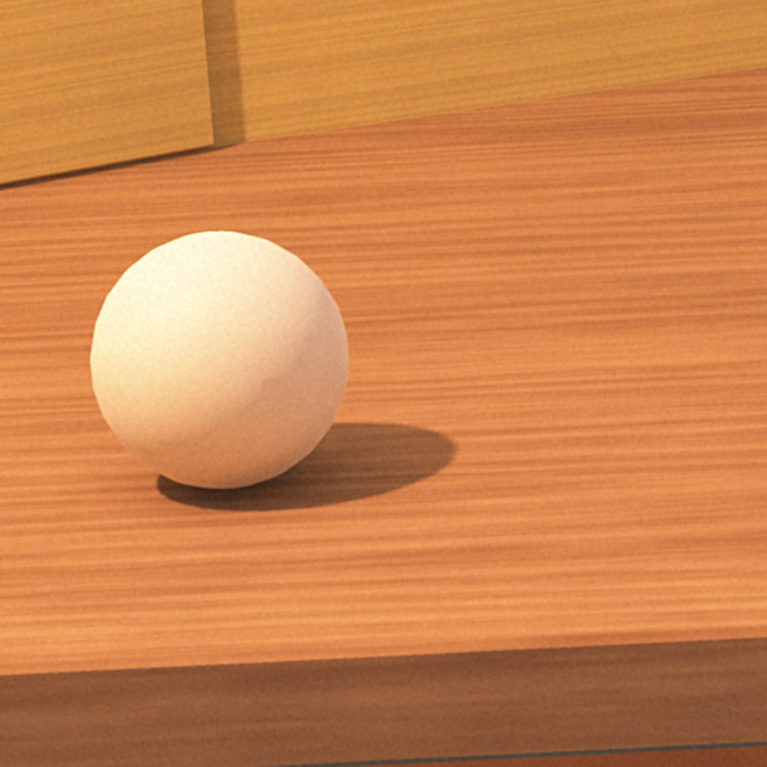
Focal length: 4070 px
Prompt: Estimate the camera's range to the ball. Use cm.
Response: 102.5cm

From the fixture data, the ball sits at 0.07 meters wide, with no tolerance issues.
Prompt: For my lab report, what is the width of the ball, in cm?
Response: 7cm

